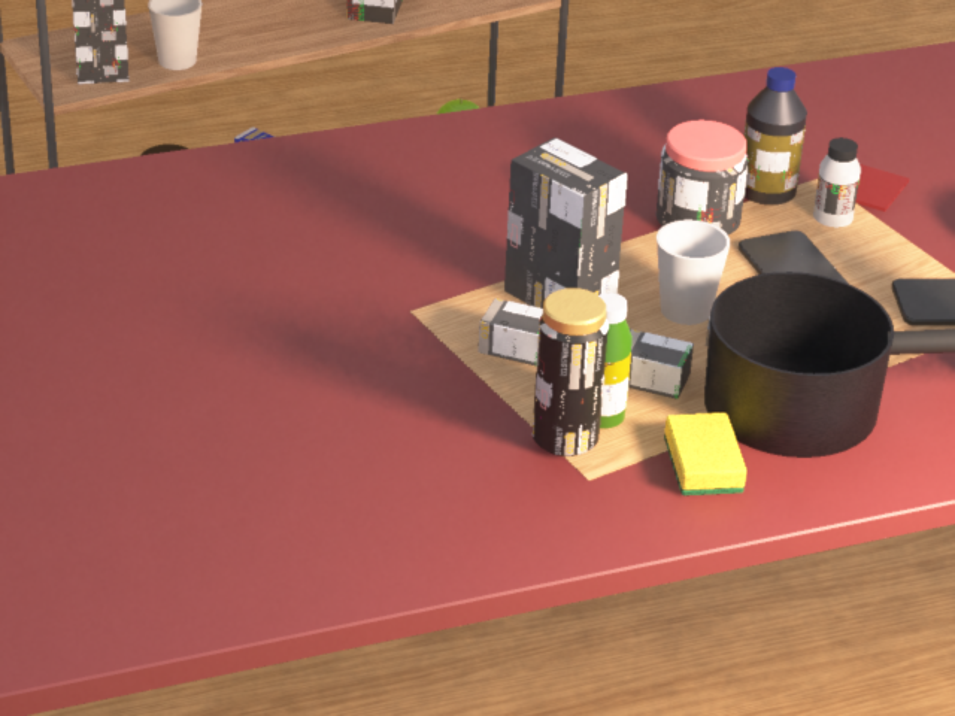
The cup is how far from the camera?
Around 2.32 m.
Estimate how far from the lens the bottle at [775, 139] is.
Around 2.51 m.
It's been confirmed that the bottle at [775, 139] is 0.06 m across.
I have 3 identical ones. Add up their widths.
0.18 m.
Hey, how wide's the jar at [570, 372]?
Around 0.06 m.
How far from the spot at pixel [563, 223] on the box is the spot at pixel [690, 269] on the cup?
Around 0.13 m.
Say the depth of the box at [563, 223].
Around 2.25 m.
